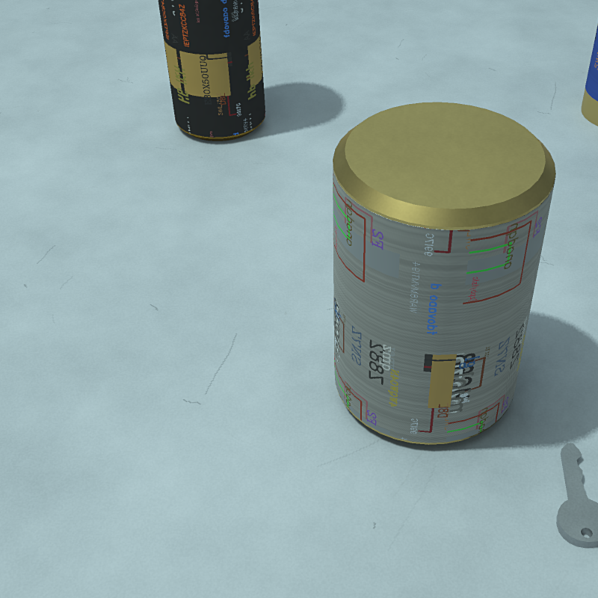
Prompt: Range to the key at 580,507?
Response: 309 millimeters

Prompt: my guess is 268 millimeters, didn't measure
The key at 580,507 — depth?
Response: 309 millimeters

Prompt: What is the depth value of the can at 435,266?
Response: 272 millimeters

